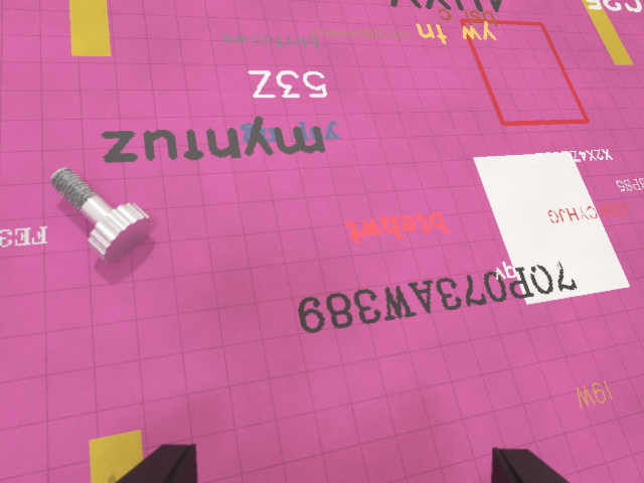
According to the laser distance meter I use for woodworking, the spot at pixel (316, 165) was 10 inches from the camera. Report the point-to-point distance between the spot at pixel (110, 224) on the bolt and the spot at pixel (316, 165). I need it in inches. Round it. 4
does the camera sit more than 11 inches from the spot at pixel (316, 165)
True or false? false
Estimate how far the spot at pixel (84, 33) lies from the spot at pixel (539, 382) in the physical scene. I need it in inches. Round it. 11
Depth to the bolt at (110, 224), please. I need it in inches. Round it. 7
